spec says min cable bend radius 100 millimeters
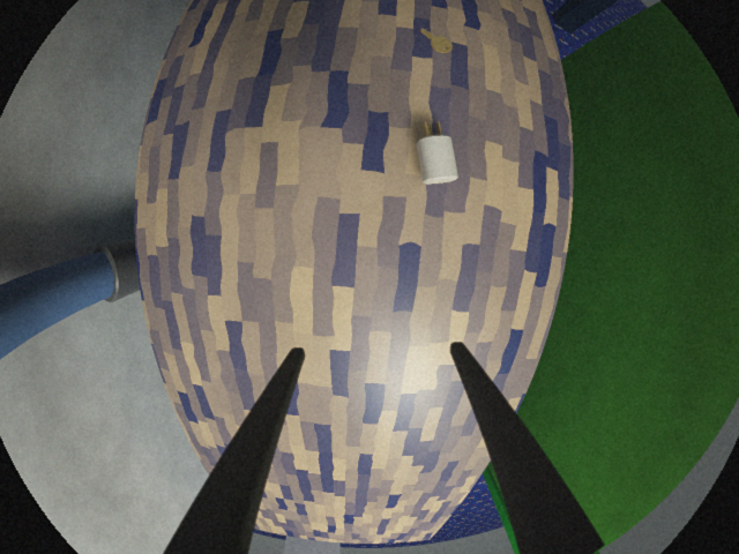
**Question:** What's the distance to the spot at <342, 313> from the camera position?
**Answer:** It's about 261 millimeters away.

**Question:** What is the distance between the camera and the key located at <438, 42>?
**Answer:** That's 187 millimeters.

